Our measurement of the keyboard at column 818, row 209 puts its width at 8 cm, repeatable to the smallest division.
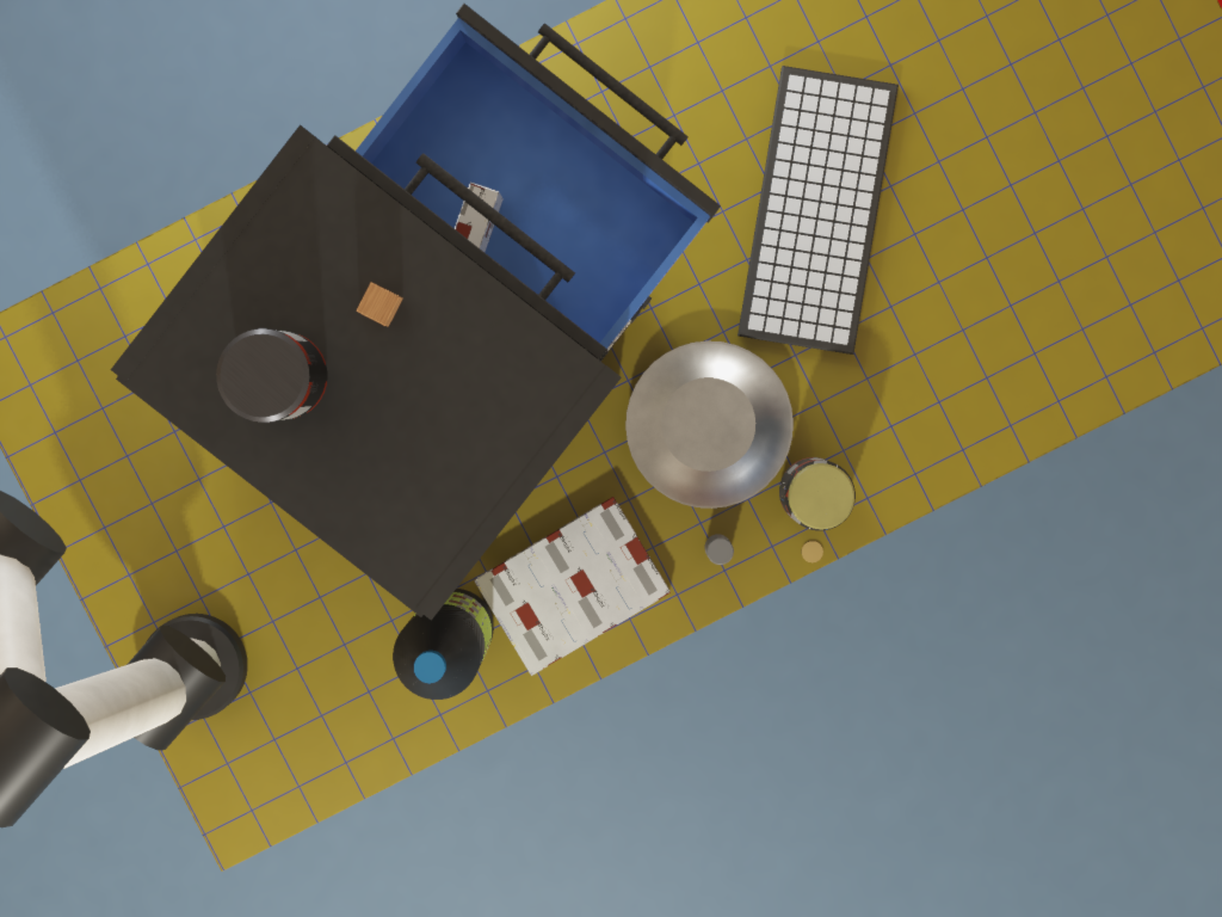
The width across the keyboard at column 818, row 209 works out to 8 cm.
